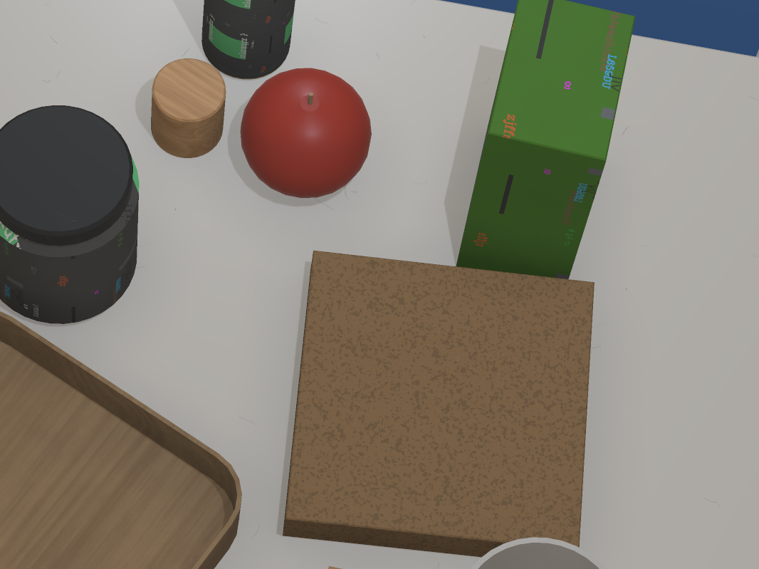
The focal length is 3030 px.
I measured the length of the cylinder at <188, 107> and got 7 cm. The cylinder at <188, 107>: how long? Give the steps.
Actual size = 7.0 cm (your figure)
Answer: 7.0 cm
